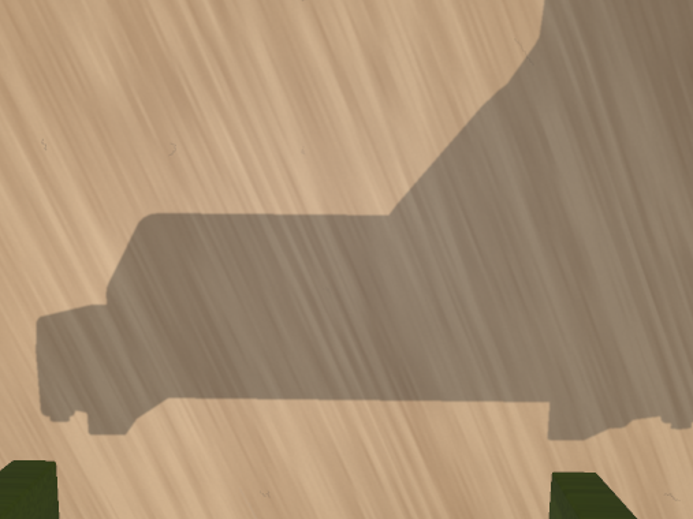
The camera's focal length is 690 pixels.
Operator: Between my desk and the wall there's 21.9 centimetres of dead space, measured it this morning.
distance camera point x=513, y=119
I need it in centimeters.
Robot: 15.9 centimetres, roughly.
